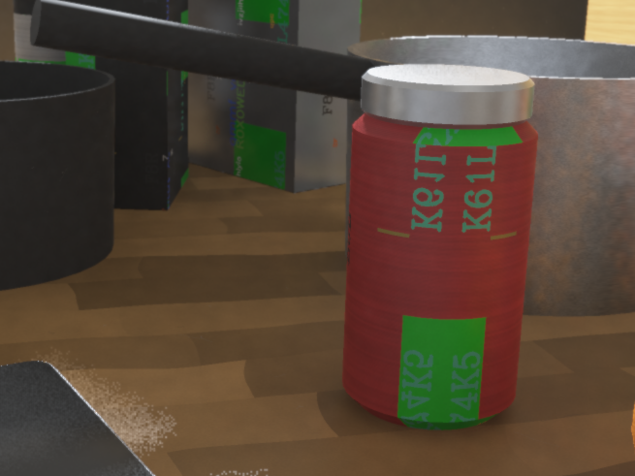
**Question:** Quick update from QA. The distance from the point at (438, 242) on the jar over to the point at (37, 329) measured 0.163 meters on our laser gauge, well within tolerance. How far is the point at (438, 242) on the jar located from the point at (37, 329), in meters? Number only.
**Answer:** 0.163

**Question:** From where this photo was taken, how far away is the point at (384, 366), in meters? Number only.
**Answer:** 0.312

